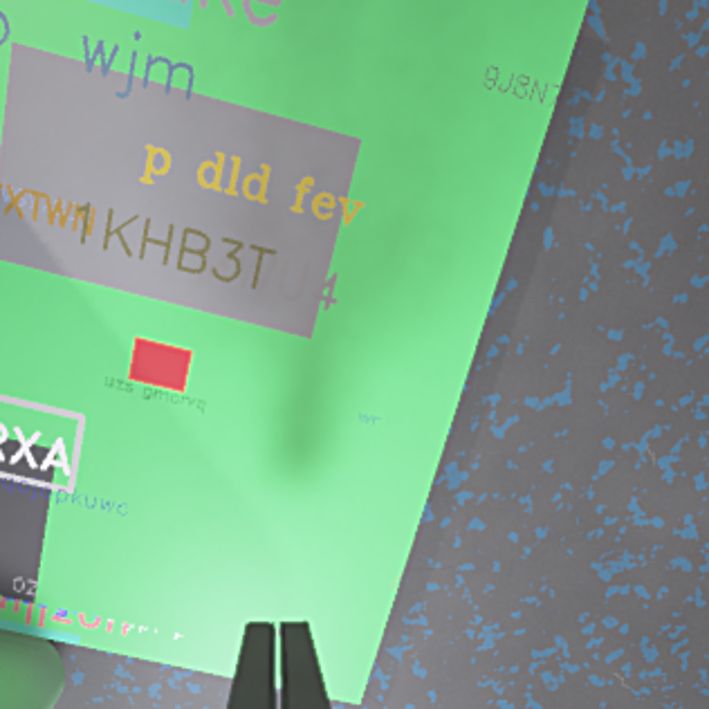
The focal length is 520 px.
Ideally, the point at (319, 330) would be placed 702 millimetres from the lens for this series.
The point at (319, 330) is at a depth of 136 millimetres.
